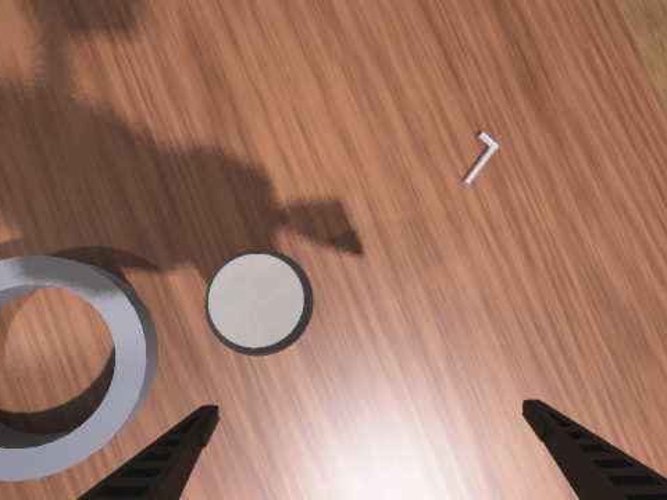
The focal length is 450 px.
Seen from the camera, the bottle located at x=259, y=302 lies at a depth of 14 cm.
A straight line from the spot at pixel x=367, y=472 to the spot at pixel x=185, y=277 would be 15 cm long.
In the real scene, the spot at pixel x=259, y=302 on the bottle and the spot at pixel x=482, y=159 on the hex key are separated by 20 cm, point to point.
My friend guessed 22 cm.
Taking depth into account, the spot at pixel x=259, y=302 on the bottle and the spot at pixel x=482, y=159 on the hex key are 20 cm apart.
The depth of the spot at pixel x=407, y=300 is 27 cm.
